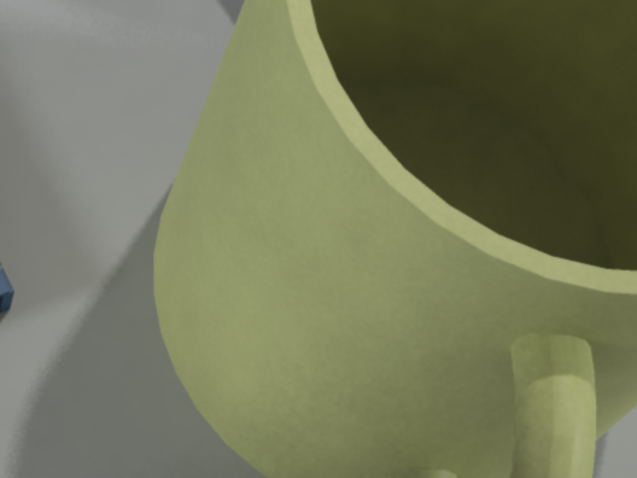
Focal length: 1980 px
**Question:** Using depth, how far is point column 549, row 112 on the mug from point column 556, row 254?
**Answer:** I get 1 inch.

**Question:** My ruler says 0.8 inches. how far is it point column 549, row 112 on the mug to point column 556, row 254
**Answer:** Based on your figure, 0.8 inches.

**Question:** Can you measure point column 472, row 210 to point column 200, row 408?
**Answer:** It comes to 2 inches.

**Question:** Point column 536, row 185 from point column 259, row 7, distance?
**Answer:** It comes to 3.5 inches.

